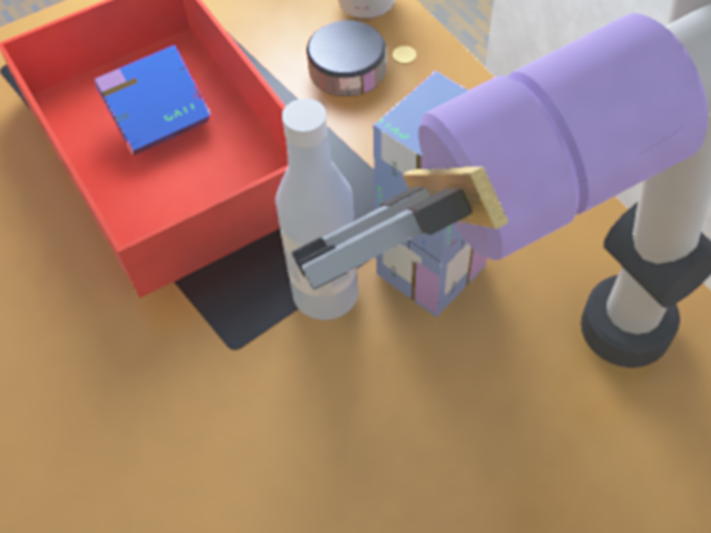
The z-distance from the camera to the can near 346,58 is 0.912 metres.
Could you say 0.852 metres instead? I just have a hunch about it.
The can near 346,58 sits 0.912 metres from the camera.
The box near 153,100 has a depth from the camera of 0.873 metres.
